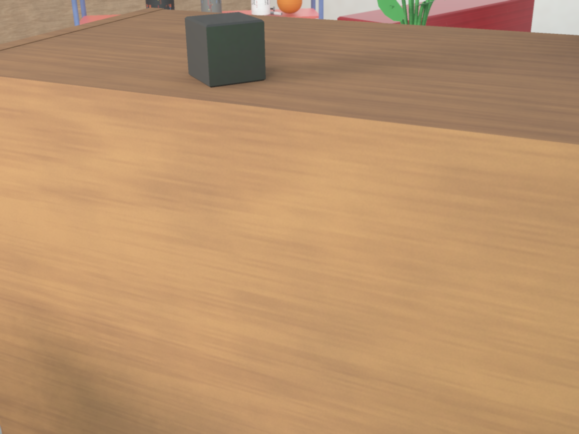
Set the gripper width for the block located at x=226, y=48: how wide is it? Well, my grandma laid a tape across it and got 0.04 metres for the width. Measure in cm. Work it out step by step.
Actual size = 4.0 cm (from the question)
Answer: 4.0 cm
